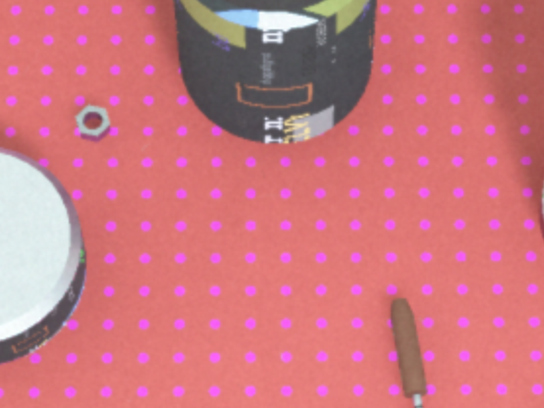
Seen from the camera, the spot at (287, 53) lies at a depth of 0.893 m.
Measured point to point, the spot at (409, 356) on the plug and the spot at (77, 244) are 0.139 m apart.
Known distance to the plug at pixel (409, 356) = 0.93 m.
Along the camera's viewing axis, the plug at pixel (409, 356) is 0.93 m out.
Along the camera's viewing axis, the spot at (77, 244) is 0.926 m out.
